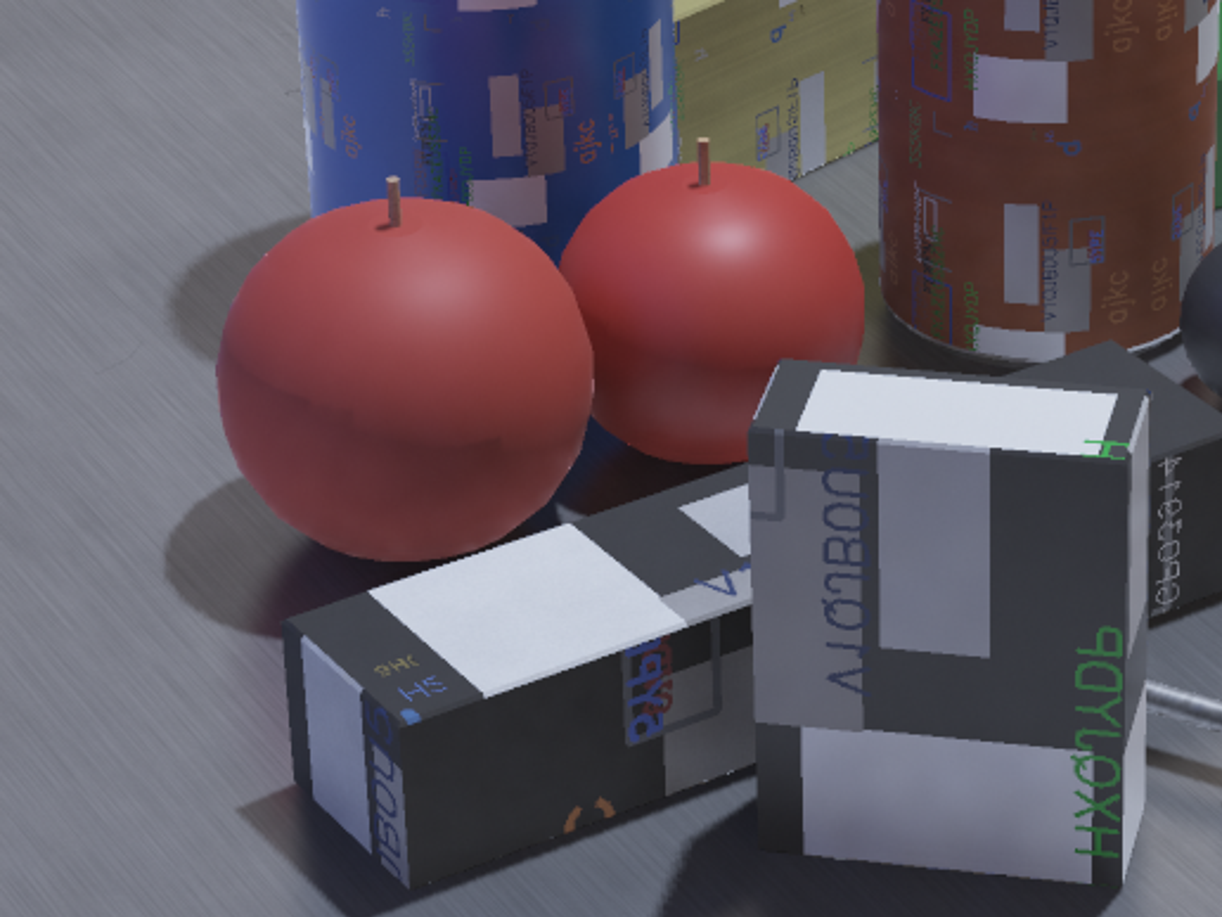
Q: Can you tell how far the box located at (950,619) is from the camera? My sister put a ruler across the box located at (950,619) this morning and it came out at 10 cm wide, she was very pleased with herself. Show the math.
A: Real size ≈ 10.0 cm (given)
Opposite edges: (753, 619), (1146, 626)
Apparent size = √((1146 − 753)² + (626 − 619)²) = 393 px
Focal length ≈ 5340 px
Distance from the camera = focal length × real size / apparent size = 5340 × 10.0 / 393 = 135.9 cm
